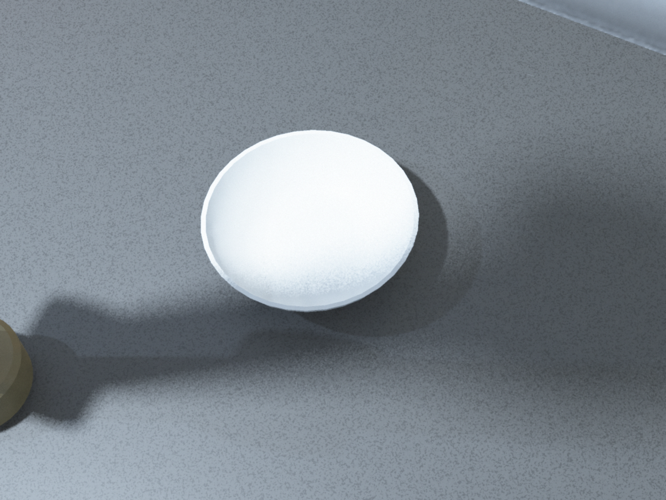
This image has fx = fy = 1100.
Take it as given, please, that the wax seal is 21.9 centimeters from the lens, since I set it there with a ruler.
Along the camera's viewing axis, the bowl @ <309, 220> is 76.9 centimeters out.
